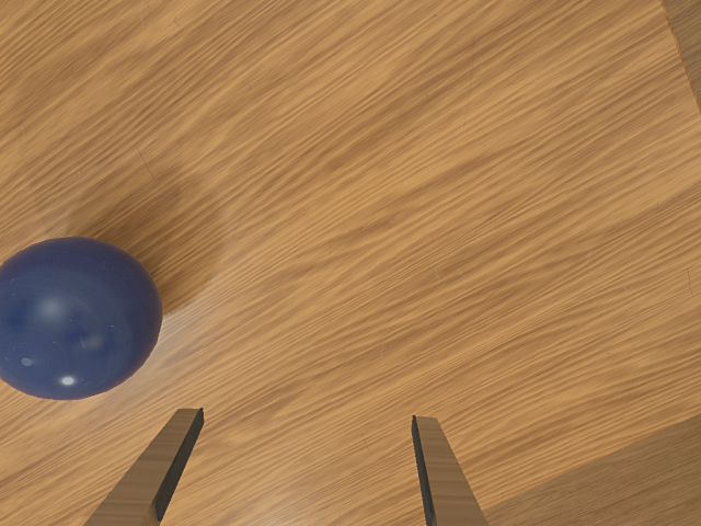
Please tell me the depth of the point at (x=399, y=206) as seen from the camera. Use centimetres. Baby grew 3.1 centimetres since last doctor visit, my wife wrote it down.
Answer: Roughly 21.9 centimetres.
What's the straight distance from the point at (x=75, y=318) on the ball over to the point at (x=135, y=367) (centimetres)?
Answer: Roughly 3.5 centimetres.
